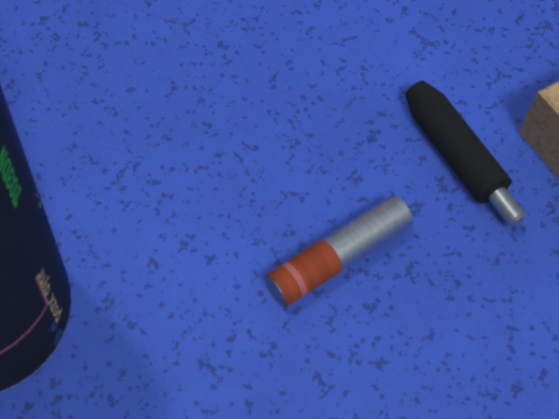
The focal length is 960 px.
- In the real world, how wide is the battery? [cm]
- 1 cm
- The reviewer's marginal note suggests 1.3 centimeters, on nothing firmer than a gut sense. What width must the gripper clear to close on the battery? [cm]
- 1 cm
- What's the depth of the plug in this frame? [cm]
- 27.4 cm
